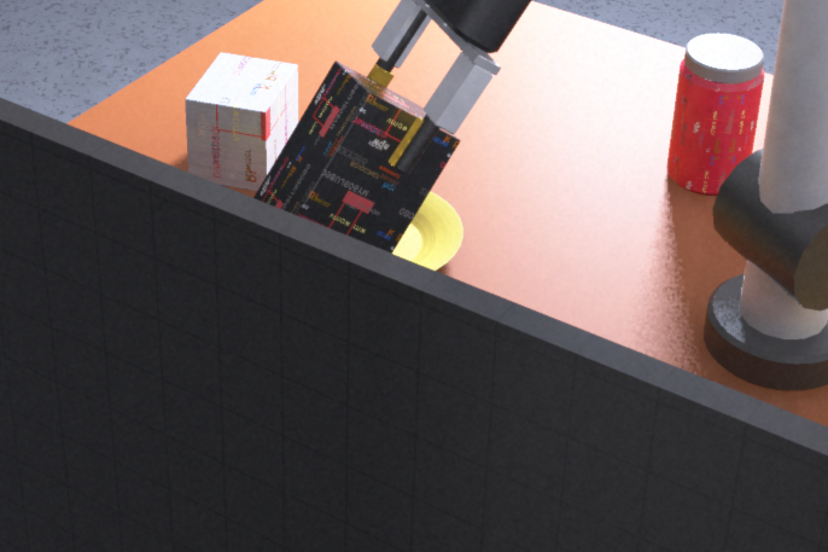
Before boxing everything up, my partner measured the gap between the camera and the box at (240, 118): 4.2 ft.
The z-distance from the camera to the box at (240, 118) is 4.2 ft.
